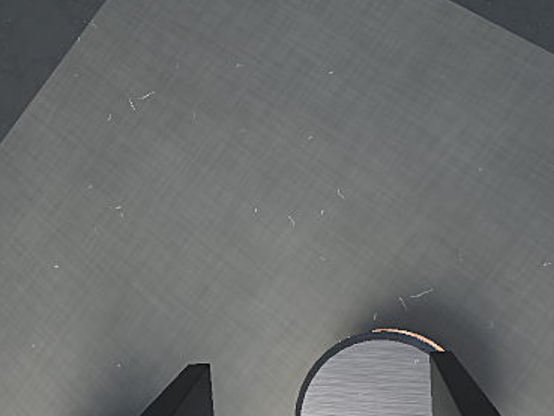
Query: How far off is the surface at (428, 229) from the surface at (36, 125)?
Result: 26.7cm
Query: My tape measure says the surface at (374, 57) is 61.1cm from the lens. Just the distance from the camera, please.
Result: 61.1cm
